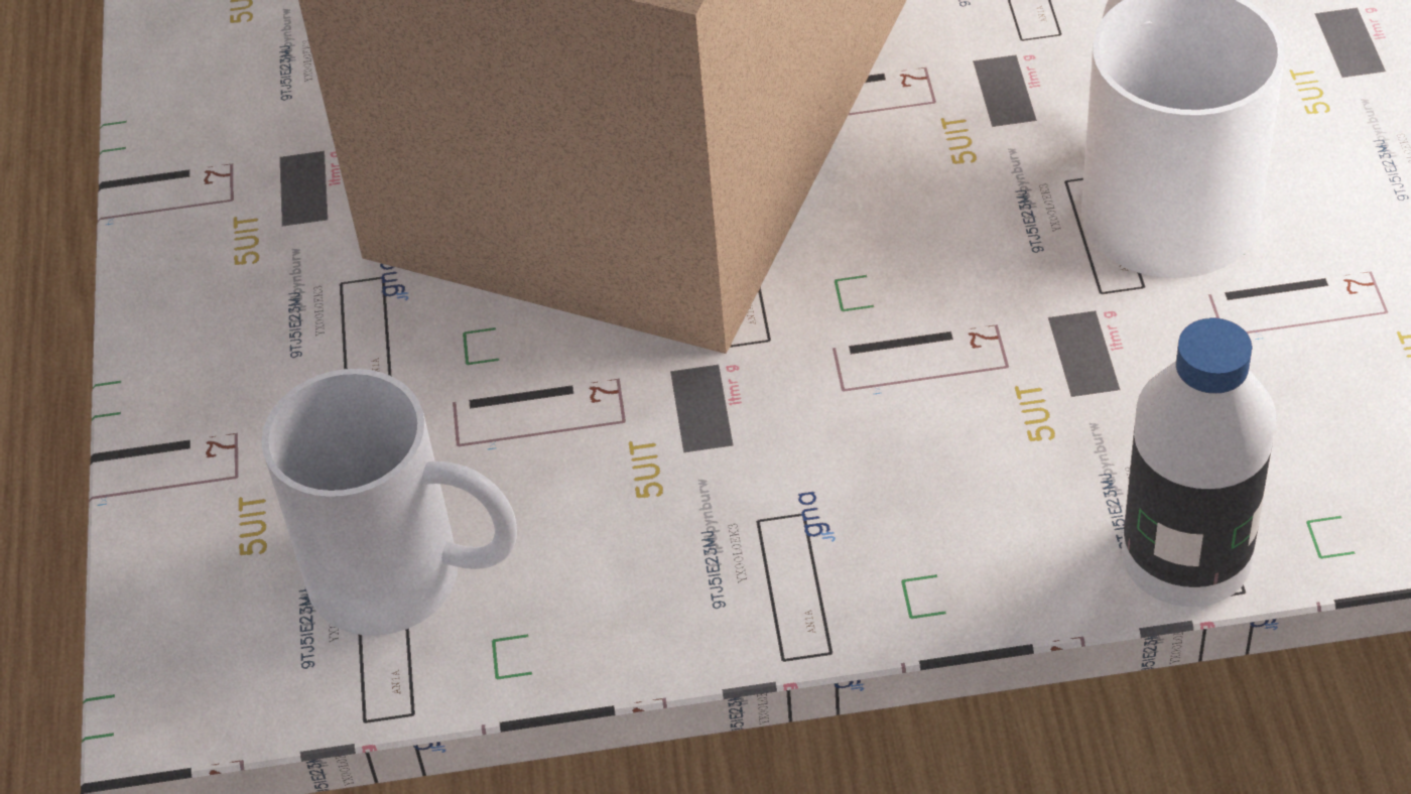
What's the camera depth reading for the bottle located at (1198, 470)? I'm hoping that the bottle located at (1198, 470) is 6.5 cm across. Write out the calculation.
Actual span ≈ 5.7 cm
Edge pixels: (1130, 454), (1267, 469)
Span in pixels = √((1267 − 1130)² + (469 − 454)²) = 138 px
Focal length ≈ 2560 px
Distance from the camera = focal length × actual span / span in pixels = 2560 × 5.7 / 138 = 105.7 cm
